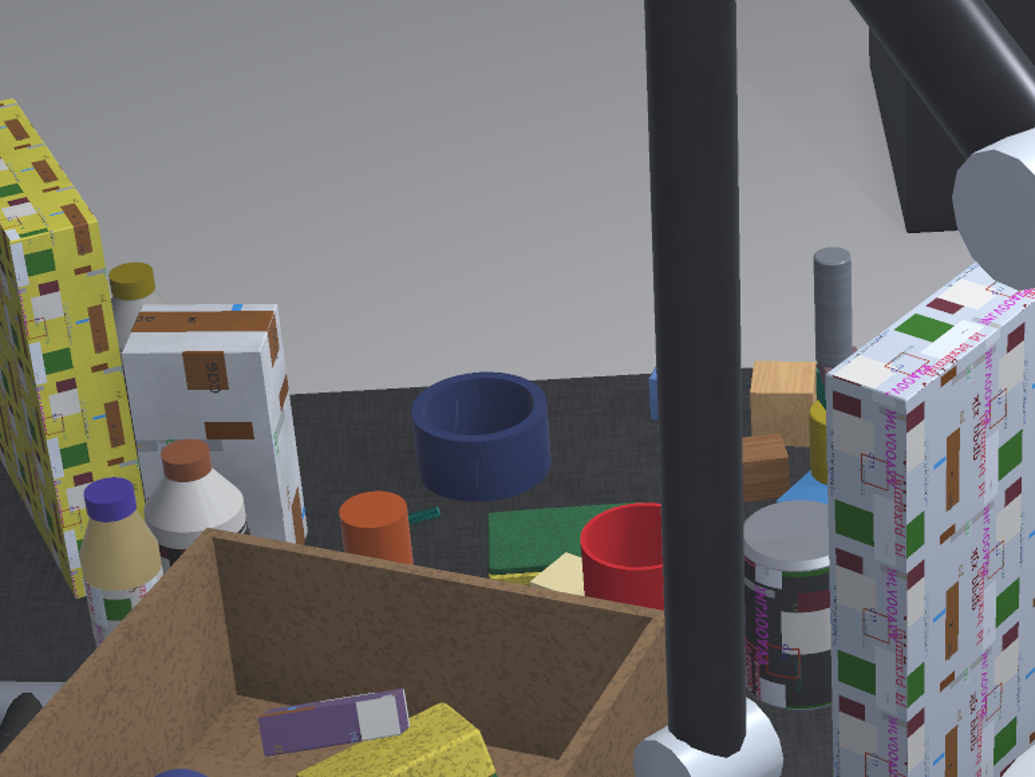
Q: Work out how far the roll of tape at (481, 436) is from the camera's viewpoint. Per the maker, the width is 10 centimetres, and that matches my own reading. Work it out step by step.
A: Actual size = 10.0 cm (your figure)
Edges: (416, 443), (548, 429)
Size in pixels = √((548 − 416)² + (443 − 429)²) = 133 px
Focal length ≈ 3020 px
Depth = focal length × actual size ÷ size in pixels = 3020 × 10.0 ÷ 133 = 227.1 cm
